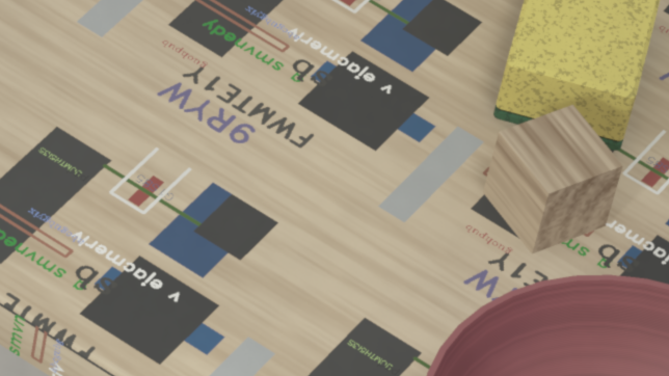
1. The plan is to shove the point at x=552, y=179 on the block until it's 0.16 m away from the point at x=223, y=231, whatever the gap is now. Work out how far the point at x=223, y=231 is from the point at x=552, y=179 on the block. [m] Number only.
0.15
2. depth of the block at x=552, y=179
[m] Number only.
2.22
